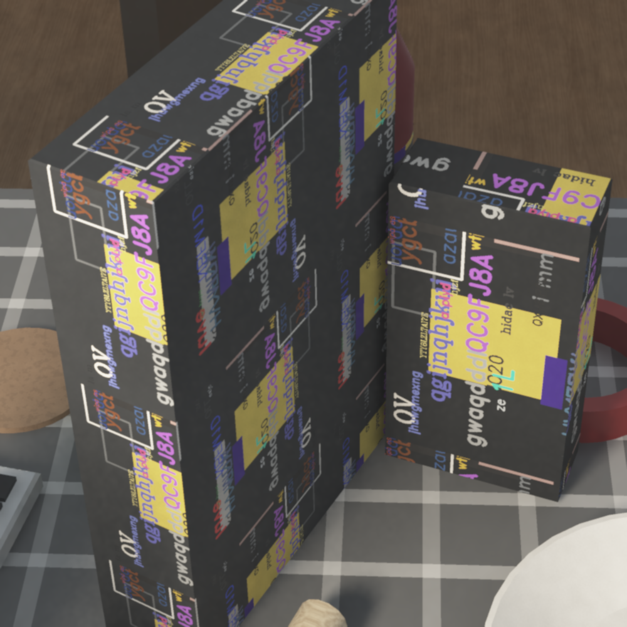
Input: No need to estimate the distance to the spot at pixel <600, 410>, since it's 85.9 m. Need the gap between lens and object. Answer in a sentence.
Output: It looks closer to 85.9 centimeters, so I'd double-check that 85.9 m.
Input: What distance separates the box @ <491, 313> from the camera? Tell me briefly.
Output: Approximately 77.6 centimeters.
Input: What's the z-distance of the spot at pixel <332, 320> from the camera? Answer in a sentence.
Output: It's 76.2 centimeters away.
